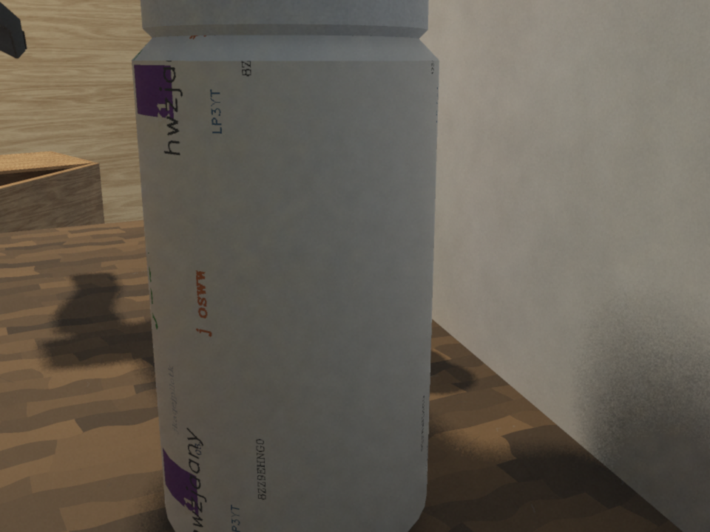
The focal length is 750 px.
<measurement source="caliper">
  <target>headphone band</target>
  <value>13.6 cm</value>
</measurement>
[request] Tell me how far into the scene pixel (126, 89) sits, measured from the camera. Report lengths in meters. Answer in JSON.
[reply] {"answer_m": 3.517}
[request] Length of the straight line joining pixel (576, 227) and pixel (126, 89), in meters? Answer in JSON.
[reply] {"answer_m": 3.562}
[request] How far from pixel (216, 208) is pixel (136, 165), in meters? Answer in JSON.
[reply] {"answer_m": 3.646}
